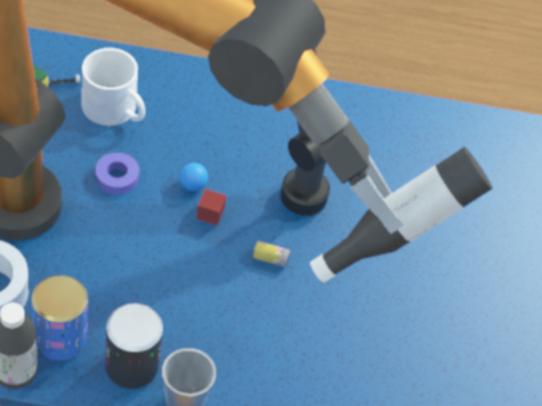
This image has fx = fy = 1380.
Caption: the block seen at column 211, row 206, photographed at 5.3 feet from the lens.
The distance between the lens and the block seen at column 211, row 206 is 5.3 feet.
